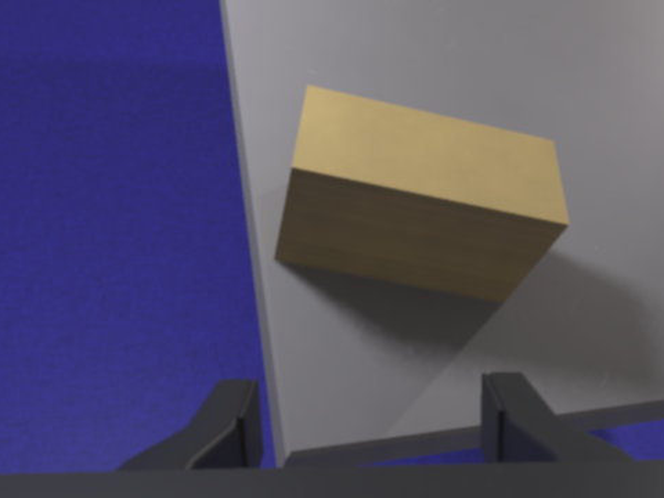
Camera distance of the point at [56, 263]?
Its depth is about 109.6 centimeters.
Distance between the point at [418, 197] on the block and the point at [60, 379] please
92.5 centimeters
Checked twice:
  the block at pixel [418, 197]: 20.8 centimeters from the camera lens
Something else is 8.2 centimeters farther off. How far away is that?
That would be 29 centimeters.
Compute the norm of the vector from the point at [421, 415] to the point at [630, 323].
I get 11.7 centimeters.
